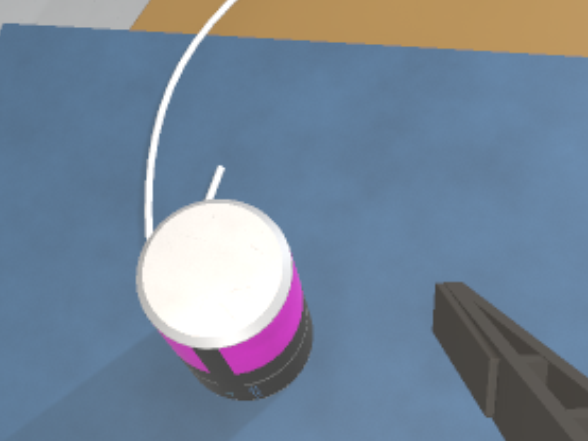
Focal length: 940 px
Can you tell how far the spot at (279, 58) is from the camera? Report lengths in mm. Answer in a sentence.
It's roughly 608 mm from the lens.
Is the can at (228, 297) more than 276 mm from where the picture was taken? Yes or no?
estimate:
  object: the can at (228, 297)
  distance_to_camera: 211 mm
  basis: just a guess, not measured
Yes
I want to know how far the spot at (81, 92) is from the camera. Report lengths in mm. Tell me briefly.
616 mm, roughly.
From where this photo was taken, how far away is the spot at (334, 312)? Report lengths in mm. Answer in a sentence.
It's about 536 mm away.
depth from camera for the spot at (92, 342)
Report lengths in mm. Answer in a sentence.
It's 544 mm away.
